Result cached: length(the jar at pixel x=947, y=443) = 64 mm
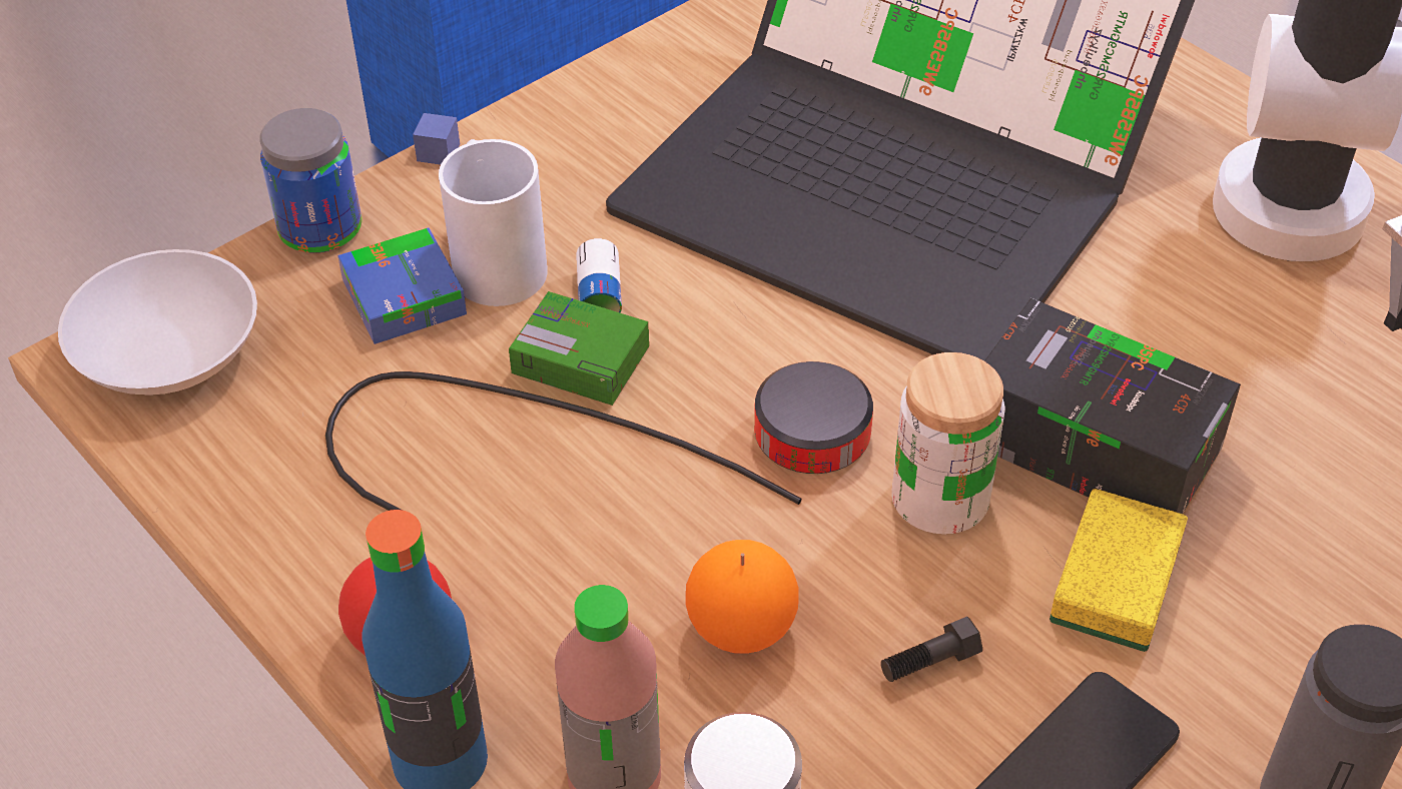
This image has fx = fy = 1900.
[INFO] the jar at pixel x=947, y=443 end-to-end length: 64 mm.
